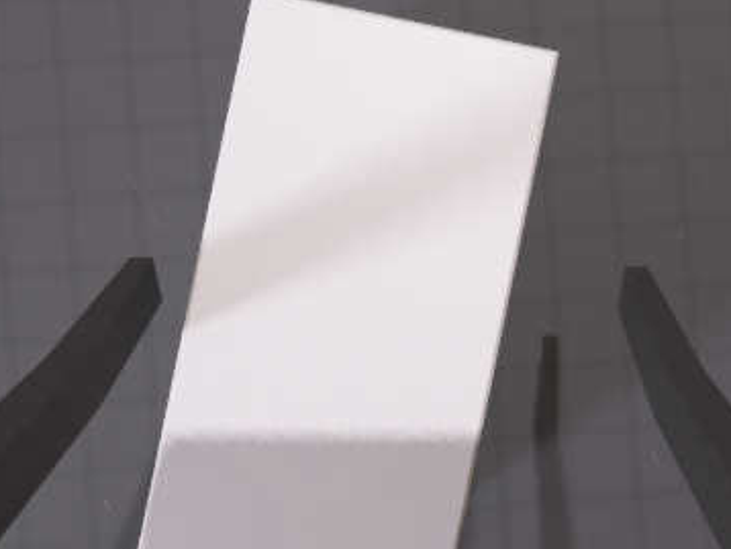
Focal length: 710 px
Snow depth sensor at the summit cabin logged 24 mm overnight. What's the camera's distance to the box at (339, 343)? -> Depth: 131 mm.
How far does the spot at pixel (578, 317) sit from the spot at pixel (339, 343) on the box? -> Estimated: 95 mm.
